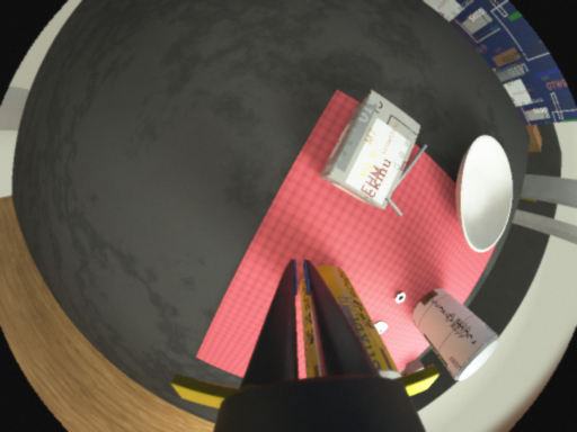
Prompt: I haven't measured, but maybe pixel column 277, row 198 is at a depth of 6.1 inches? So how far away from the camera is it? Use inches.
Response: about 7 inches

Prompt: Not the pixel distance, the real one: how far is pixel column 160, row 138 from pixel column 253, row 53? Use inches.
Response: about 5.4 inches

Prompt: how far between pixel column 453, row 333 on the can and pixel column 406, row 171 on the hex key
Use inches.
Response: about 7.3 inches

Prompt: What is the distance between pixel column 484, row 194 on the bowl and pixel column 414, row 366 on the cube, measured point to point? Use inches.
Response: about 12.1 inches

